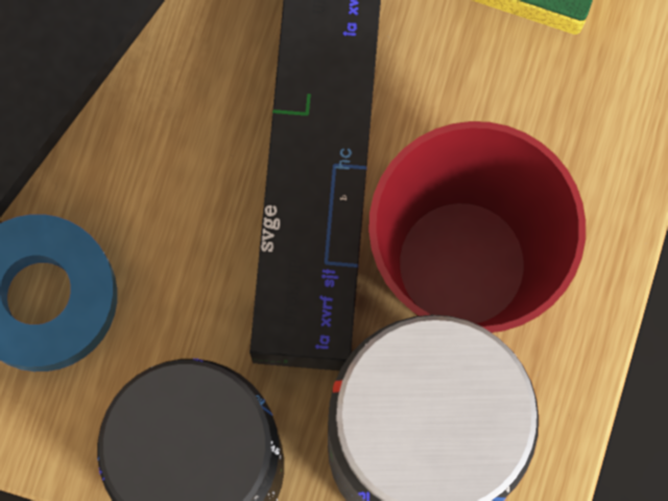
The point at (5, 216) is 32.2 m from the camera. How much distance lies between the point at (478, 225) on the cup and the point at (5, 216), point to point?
8.7 inches
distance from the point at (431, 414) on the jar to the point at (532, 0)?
9.8 inches
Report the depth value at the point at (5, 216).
About 32.2 inches, going by the photo. Is 32.2 m a typo?
